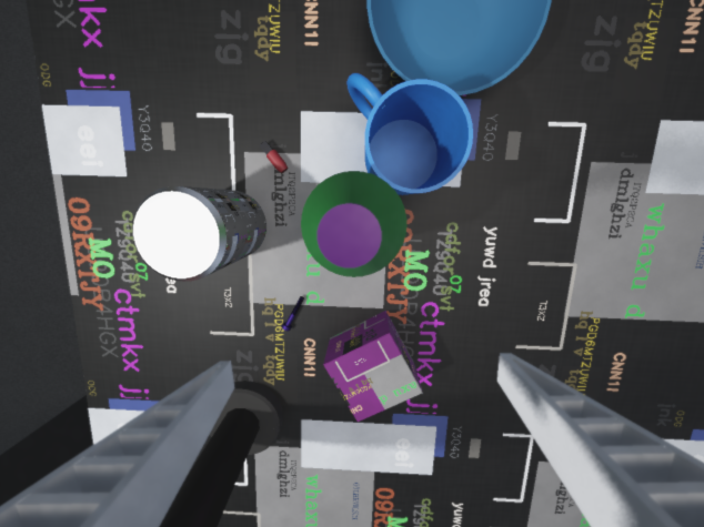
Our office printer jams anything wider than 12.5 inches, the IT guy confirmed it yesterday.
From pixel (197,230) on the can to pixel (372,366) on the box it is 7.8 inches.
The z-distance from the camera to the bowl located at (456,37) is 11.9 inches.
